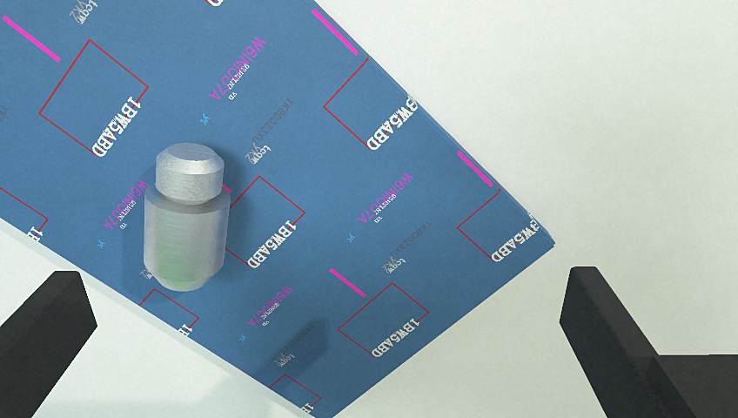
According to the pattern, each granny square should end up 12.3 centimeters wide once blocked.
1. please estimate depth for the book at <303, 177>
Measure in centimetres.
16.2 centimeters
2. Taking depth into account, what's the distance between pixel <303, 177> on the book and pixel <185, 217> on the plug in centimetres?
3.9 centimeters
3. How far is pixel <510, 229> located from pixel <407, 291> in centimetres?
4.3 centimeters
